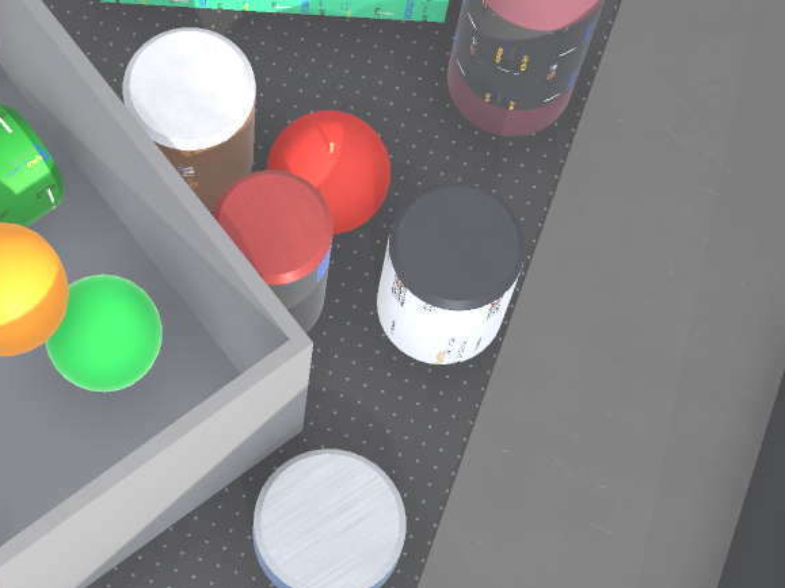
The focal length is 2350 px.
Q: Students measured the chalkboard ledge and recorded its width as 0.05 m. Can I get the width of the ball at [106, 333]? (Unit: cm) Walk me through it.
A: Depth ≈ 131.3 cm
Opposite edges: (64, 316), (156, 356)
Span in pixels = sqrt((156 - 64)^2 + (356 - 316)^2) = 100 px
Actual span = depth * span in pixels / focal length = 131.3 * 100 / 2350 = 5.6 cm
